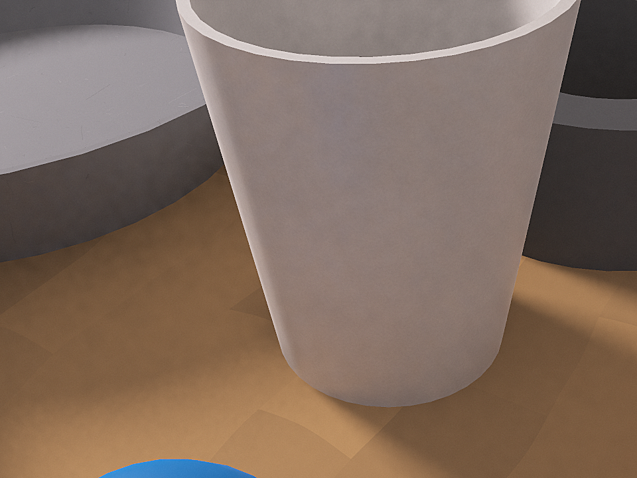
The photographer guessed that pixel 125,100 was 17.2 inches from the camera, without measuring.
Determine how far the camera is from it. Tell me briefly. Maybe 15.7 inches.
